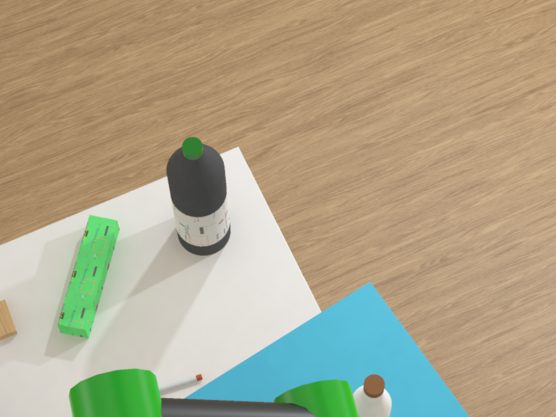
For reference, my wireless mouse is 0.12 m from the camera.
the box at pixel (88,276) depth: 2.39 m
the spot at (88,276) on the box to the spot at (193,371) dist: 0.23 m
